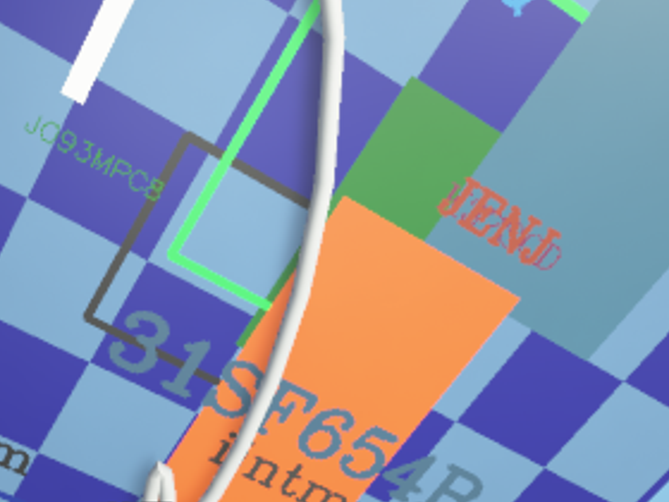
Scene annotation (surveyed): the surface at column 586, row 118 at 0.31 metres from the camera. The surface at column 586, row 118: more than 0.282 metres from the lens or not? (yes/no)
yes

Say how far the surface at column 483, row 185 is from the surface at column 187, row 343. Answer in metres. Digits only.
0.143

